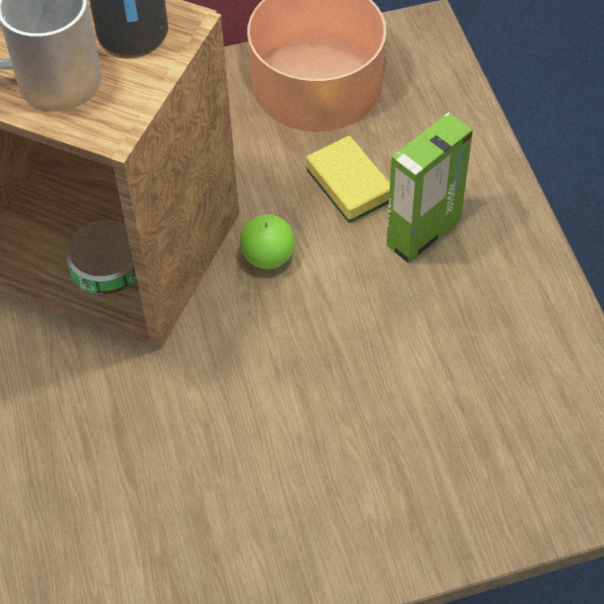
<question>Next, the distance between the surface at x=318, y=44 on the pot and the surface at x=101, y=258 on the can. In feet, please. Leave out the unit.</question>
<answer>1.5</answer>
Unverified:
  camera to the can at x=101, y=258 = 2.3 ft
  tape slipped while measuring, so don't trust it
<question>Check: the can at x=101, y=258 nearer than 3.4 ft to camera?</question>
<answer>no</answer>
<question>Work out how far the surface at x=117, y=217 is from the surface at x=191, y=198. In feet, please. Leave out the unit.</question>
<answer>0.6</answer>
